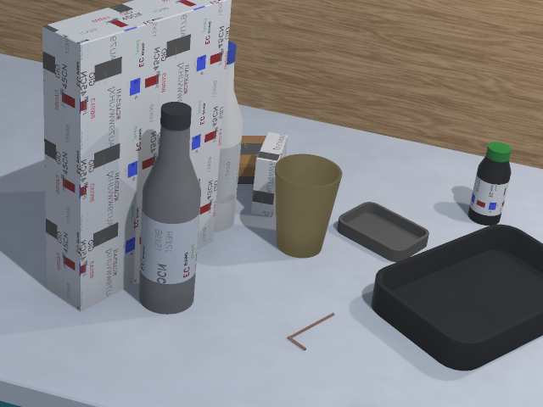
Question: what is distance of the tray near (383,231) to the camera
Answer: 1.328 m

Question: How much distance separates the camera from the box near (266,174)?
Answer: 1.31 m

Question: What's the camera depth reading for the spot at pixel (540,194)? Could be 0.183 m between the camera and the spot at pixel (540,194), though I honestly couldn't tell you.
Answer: 1.454 m

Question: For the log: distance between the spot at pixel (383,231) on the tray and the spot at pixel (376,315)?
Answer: 0.171 m

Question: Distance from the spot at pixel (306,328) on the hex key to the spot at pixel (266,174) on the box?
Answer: 0.239 m

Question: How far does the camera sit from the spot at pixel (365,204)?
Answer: 1.356 m

